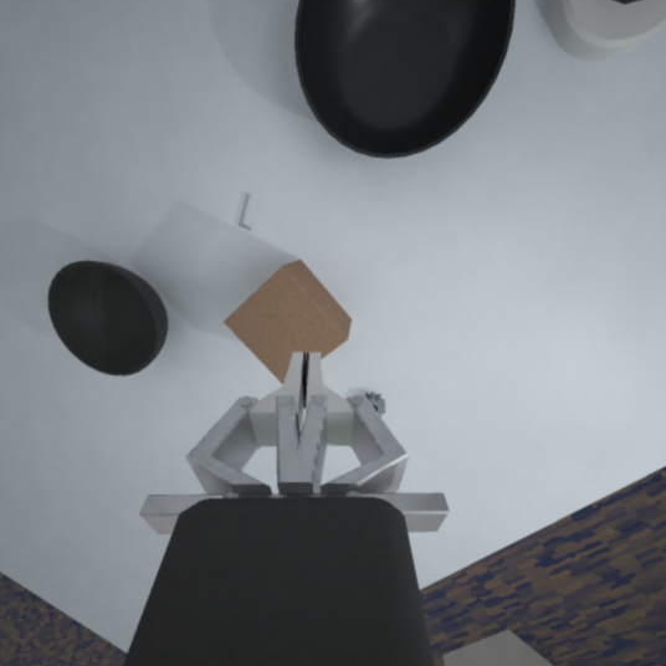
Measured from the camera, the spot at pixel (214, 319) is 0.338 m away.
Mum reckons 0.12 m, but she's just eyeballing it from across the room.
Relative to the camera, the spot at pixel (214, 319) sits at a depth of 0.338 m.
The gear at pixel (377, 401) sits 0.332 m from the camera.
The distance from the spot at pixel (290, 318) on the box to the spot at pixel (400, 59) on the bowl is 0.238 m.
